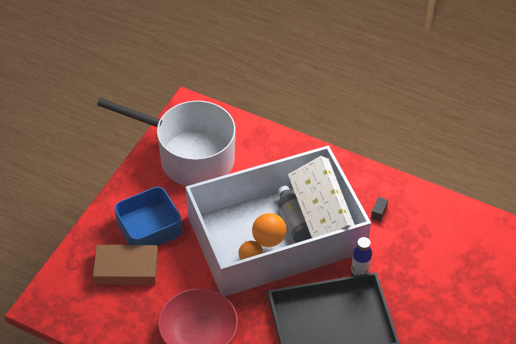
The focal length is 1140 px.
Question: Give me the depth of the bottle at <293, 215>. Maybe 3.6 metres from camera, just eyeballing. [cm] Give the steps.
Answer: Physical span: about 5.0 cm
Edge pixels: (282, 217), (301, 210)
Apparent span = sqrt((301 - 282)^2 + (217 - 210)^2) = 20 px
Distance from the camera = focal length * physical span / apparent span = 1140 * 5.0 / 20 = 285.0 cm
